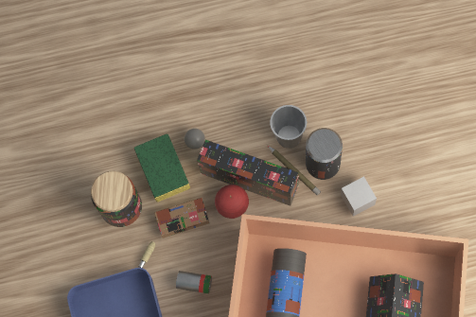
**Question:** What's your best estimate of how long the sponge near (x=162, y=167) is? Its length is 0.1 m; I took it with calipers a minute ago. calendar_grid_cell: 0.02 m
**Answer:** 0.1 m.

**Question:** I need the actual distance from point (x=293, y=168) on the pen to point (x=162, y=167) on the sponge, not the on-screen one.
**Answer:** 0.22 m.

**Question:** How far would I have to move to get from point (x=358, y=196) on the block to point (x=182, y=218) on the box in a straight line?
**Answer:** 0.29 m.

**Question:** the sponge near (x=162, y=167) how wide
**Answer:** 0.06 m.

